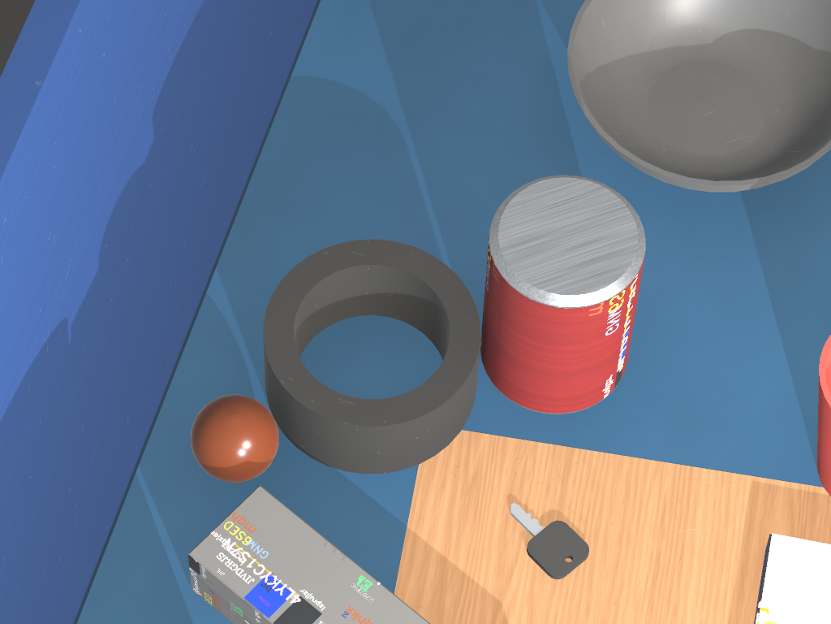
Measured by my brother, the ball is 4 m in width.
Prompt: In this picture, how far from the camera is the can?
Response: approximately 139cm

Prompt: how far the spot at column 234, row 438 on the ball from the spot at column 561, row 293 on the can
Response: approximately 17cm

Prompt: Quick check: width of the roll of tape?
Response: approximately 10cm

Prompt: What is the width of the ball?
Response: 4 m can't be right. It looks like about 4cm.

